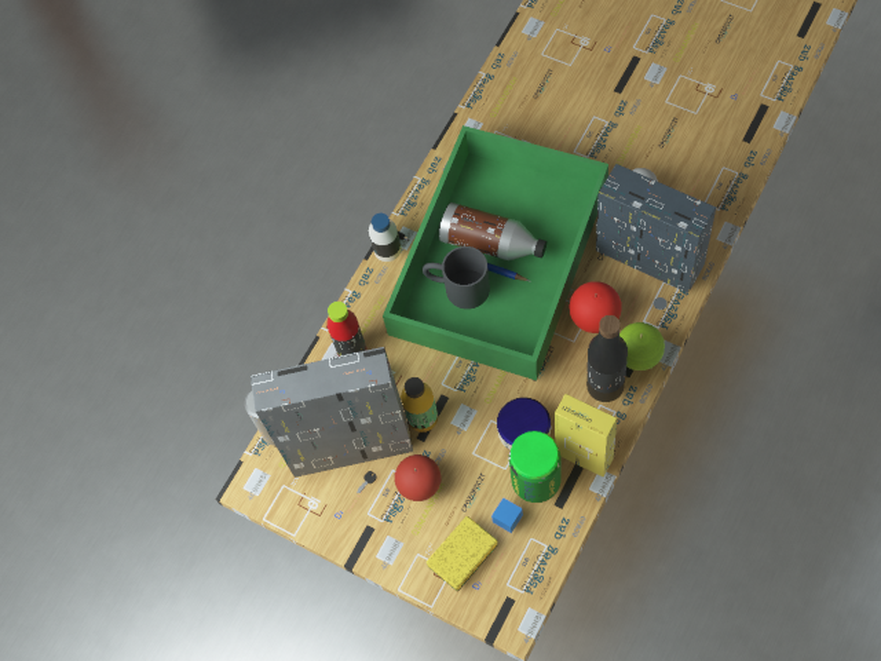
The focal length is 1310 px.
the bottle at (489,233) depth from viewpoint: 2.16m
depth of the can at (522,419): 2.06m
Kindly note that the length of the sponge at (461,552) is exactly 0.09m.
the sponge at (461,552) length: 0.09m
